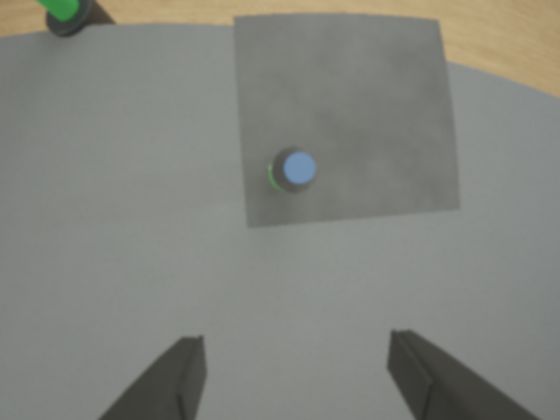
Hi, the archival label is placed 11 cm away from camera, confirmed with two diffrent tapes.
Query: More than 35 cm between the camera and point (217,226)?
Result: yes
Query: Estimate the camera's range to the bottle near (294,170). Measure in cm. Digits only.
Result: 35.1
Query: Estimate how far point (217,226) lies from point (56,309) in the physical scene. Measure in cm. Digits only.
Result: 31.5
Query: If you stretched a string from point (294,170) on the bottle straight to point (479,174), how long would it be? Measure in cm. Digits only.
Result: 35.8
